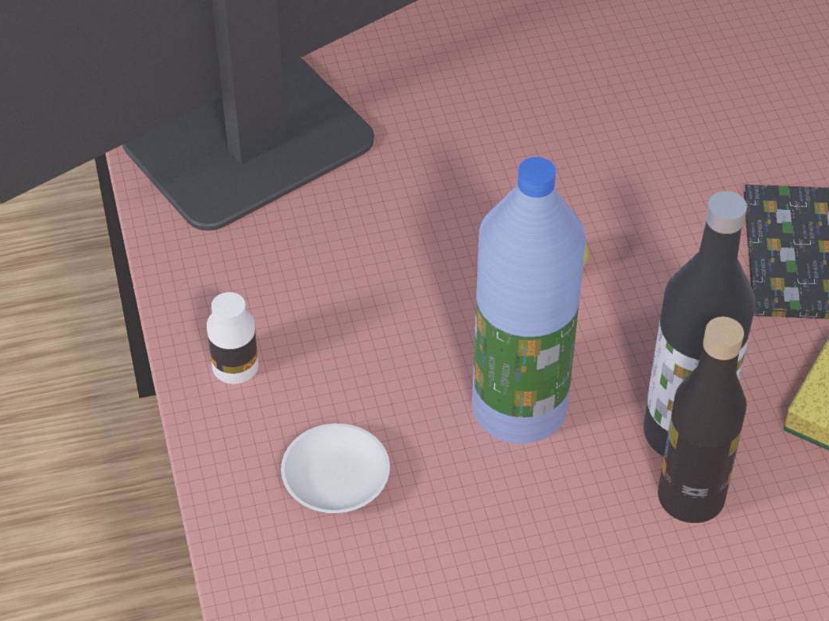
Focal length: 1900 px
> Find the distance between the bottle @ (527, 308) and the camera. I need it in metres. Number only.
1.57
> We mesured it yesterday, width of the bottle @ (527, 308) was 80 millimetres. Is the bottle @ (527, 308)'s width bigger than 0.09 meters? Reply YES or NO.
NO.
